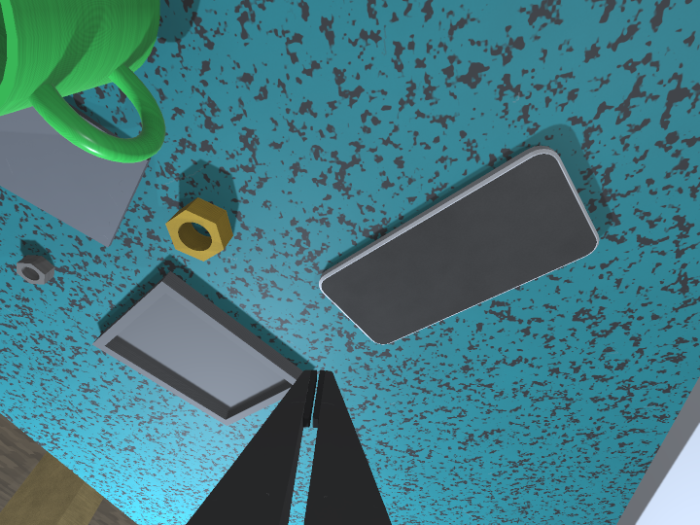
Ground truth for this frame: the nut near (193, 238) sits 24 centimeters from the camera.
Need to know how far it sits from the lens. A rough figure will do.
24 centimeters

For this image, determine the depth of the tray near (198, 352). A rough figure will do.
about 32 centimeters

